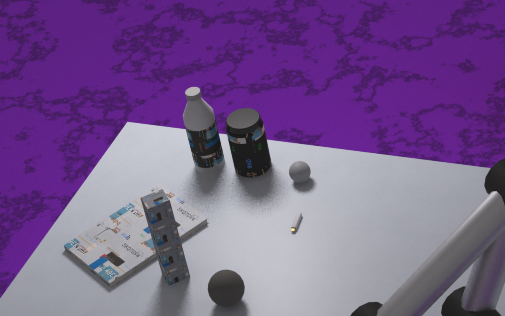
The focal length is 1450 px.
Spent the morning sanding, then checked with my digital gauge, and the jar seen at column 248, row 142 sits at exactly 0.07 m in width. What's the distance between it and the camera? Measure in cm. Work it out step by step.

True span ~ 7.0 cm (as stated)
Opposite edges: (229, 146), (266, 138)
Span in the image = sqrt((266 - 229)**2 + (146 - 138)**2) = 38 px
Depth = focal length * true span / span in the image = 1450 * 7.0 / 38 = 267.1 cm
